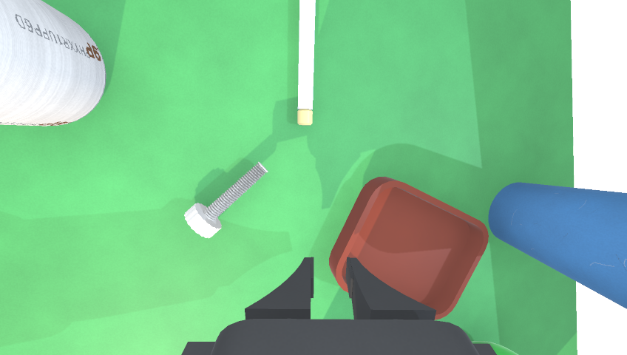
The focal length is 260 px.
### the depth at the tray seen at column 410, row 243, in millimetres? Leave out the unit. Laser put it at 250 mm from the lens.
250

